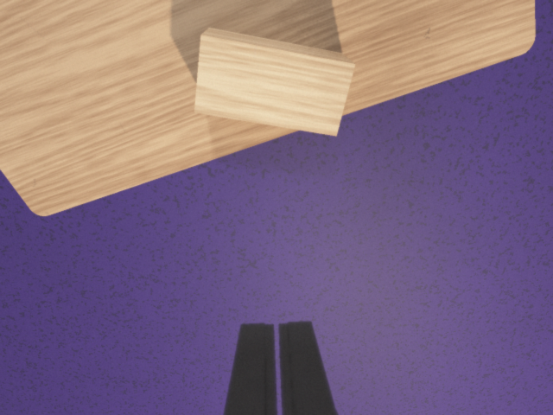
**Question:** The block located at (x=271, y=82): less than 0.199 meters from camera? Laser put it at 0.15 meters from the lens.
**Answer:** yes

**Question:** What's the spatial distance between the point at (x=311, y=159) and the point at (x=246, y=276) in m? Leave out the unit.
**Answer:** 0.078

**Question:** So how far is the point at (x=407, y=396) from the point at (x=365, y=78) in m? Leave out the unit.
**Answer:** 0.226

